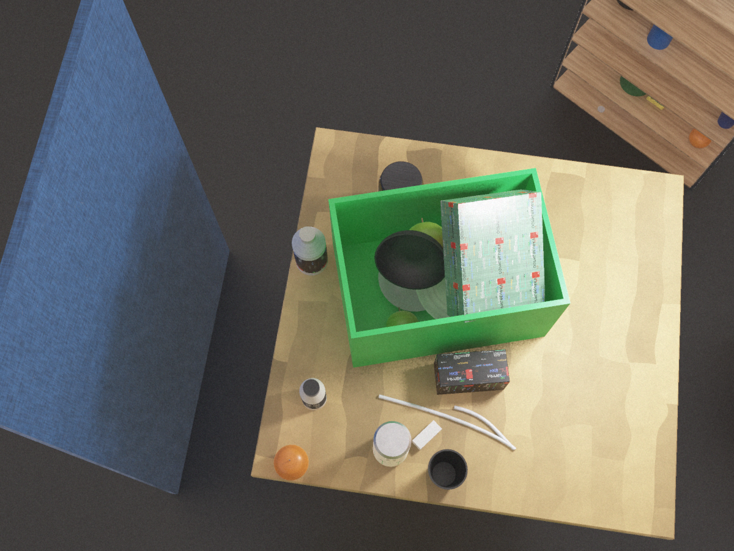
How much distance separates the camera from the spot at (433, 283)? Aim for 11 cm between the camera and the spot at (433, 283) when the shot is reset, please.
around 153 cm

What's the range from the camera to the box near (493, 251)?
around 144 cm

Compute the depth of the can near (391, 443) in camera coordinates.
around 147 cm

